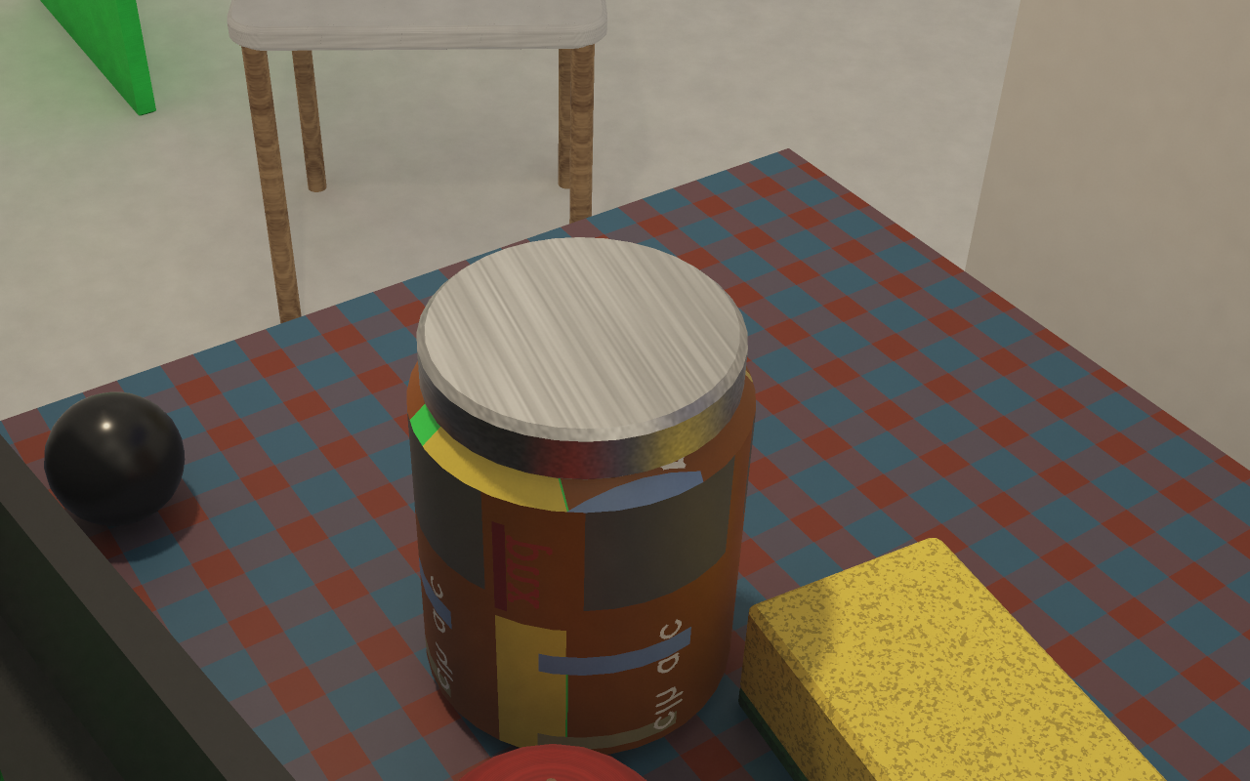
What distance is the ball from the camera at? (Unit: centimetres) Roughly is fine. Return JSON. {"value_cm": 44}
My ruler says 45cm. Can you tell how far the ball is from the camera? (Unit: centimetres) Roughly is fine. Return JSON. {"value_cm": 45}
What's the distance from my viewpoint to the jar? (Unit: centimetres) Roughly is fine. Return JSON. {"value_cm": 35}
